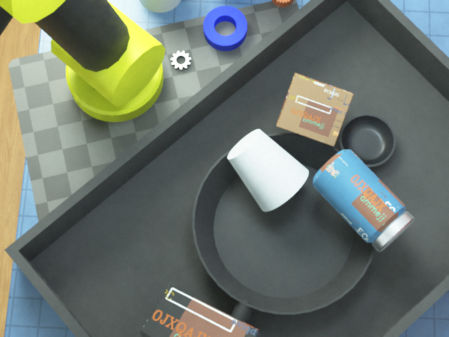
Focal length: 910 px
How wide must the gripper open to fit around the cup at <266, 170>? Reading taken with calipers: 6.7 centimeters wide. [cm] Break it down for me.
True span ≈ 6.7 cm (from the question)
So the width is 6.7 cm.
